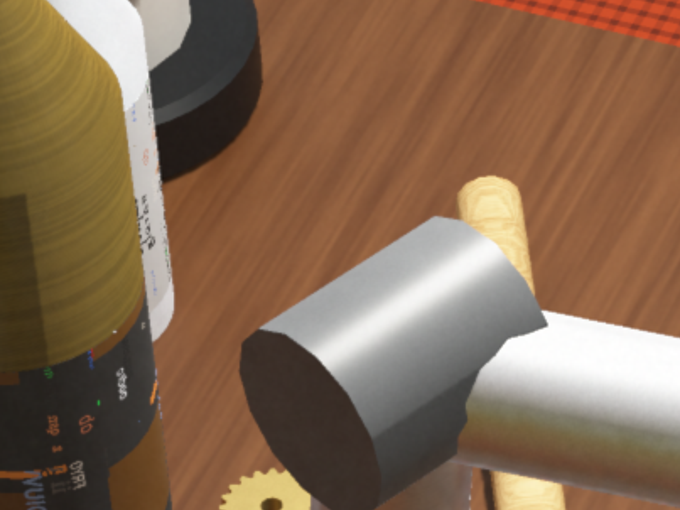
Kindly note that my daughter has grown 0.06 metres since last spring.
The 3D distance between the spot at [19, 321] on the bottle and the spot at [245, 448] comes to 0.2 metres.
